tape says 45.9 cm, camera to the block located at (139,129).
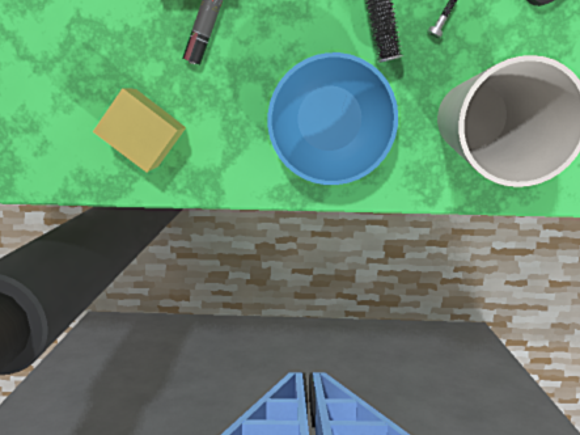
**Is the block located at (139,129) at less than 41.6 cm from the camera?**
no

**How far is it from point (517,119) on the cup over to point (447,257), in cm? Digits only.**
83.3

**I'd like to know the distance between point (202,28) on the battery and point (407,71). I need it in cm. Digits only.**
17.8

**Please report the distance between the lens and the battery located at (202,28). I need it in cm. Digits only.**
46.6

